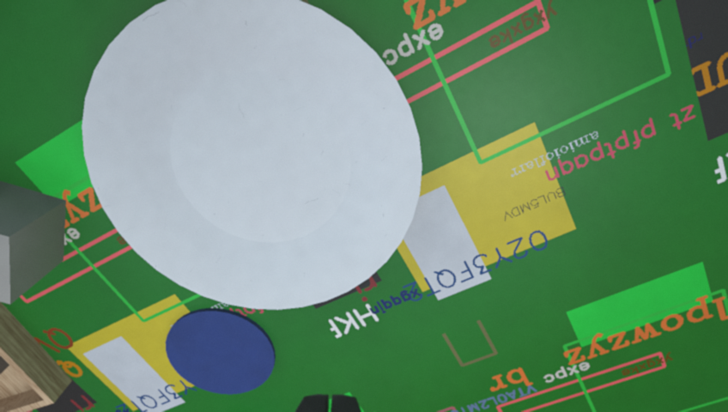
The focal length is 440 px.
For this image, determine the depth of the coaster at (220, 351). Approximately 14.5 inches
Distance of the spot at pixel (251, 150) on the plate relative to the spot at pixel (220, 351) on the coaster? Approximately 7.1 inches
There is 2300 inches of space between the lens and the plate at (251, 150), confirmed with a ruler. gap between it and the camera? That 2300 inches doesn't fit this picture. I'd estimate 11.5 inches.
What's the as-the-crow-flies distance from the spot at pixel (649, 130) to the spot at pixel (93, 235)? Approximately 15.5 inches
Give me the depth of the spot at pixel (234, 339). Approximately 14.3 inches
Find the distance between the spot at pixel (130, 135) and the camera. Approximately 11.1 inches
